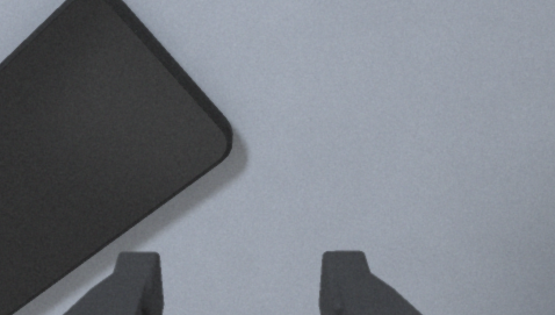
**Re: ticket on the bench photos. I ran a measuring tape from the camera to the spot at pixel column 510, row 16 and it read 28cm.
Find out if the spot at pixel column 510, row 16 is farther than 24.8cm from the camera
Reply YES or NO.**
YES

